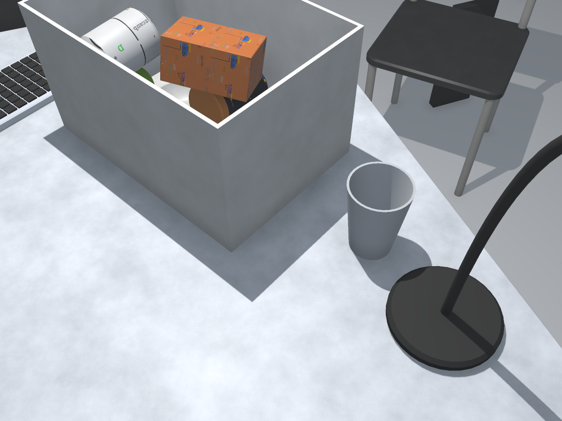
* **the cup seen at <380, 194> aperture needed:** 7.2 centimetres.
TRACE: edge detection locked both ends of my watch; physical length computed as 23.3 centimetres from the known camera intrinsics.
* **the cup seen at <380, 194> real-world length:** 12.8 centimetres.
